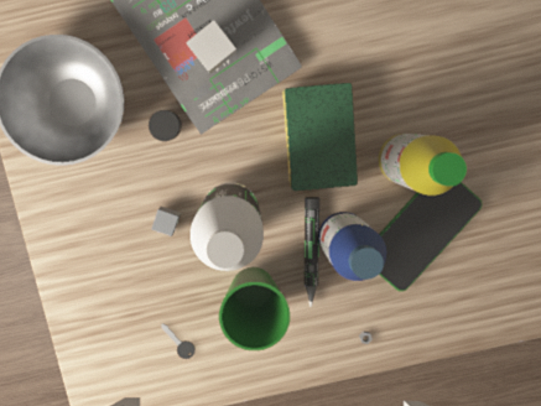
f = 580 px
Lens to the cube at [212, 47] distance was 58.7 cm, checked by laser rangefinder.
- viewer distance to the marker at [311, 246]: 65.6 cm
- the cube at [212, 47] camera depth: 58.7 cm
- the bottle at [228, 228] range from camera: 48.3 cm
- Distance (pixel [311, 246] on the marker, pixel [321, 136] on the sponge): 12.5 cm
